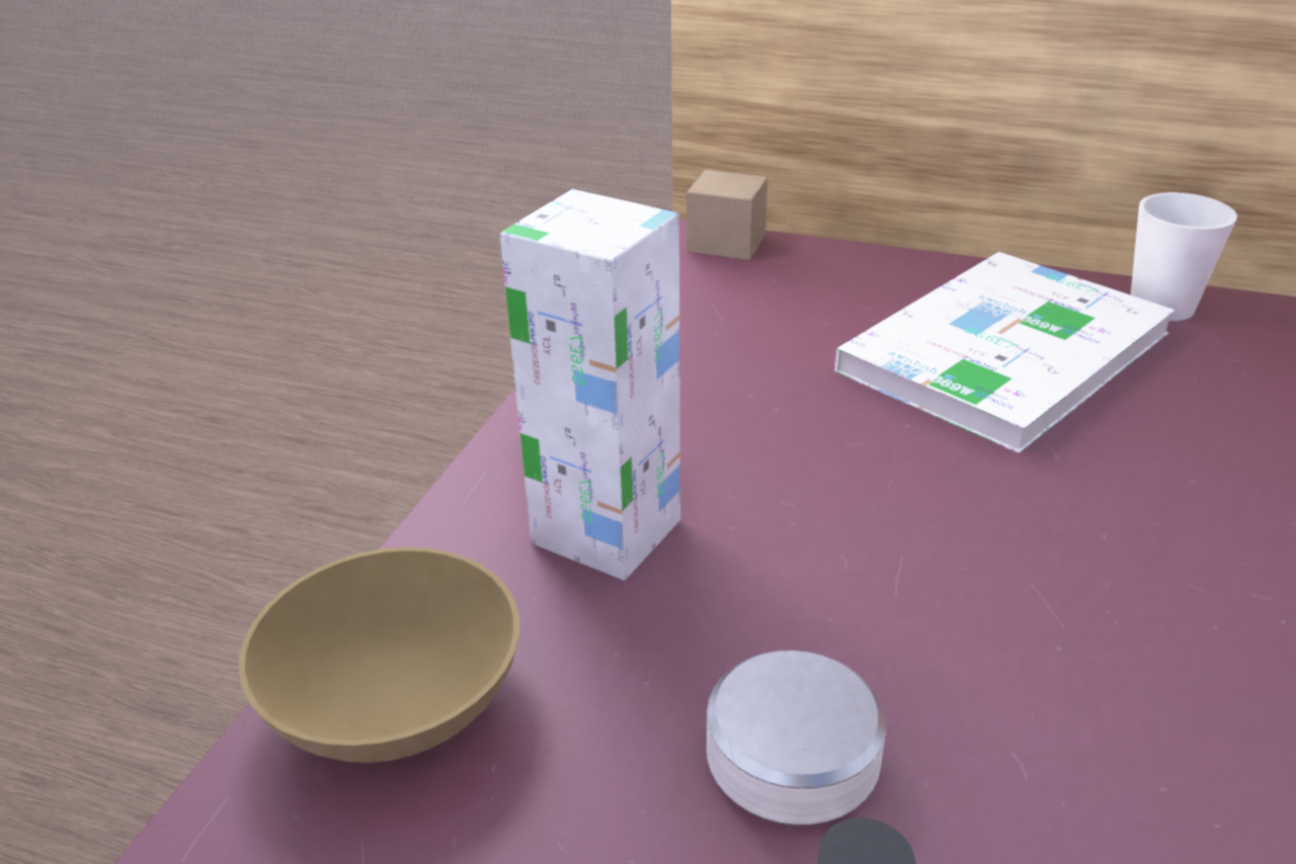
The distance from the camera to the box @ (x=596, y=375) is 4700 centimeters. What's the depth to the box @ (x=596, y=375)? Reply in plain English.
About 60 centimeters, going by the photo. Is 4700 centimeters a typo?

